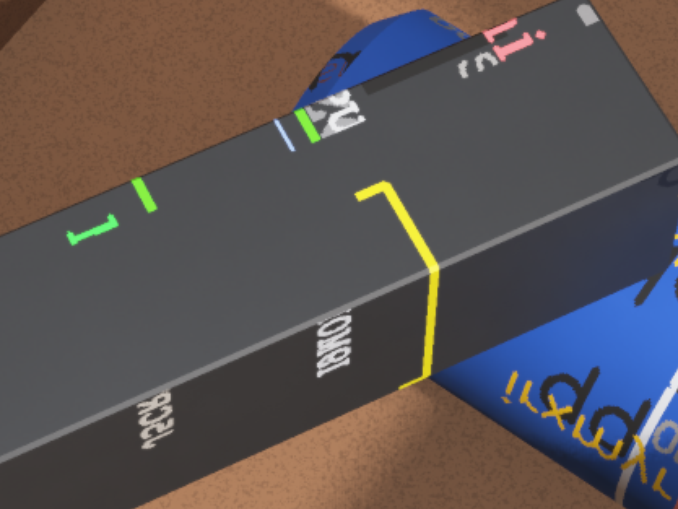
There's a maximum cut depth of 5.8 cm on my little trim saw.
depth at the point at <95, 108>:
61.1 cm
